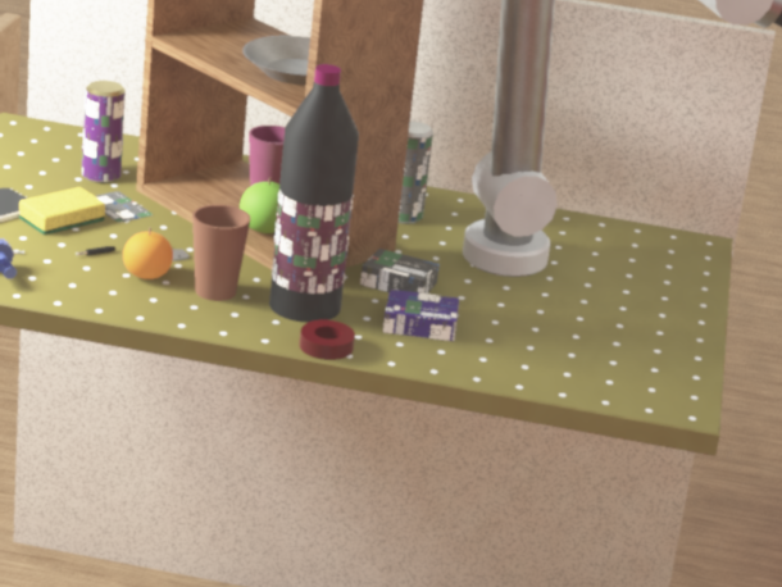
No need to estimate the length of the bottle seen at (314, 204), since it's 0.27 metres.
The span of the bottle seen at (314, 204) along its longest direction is 0.27 metres.
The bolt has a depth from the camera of 1.94 metres.
